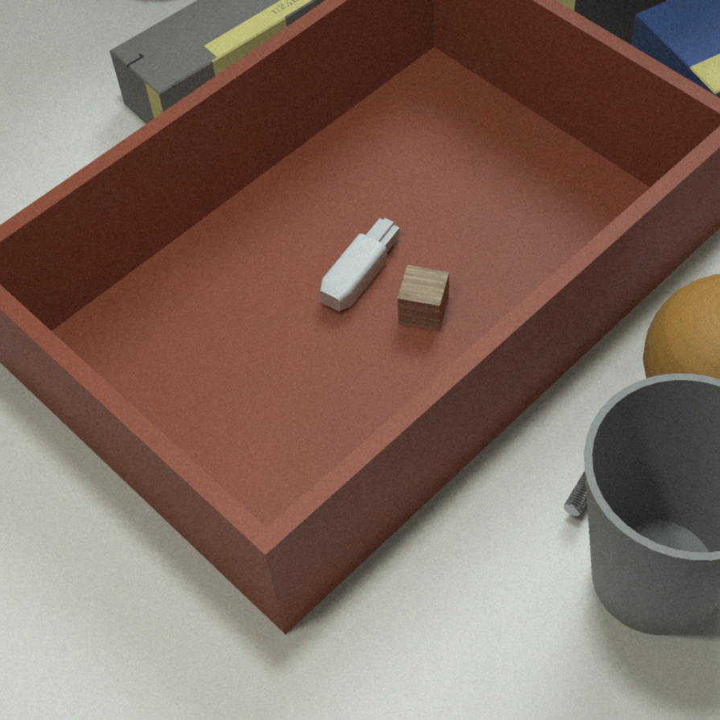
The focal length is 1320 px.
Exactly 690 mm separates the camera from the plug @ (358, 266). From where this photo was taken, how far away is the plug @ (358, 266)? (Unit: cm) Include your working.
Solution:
Distance from the camera: about 69.0 cm (from the question)
So the depth is 69.0 cm.
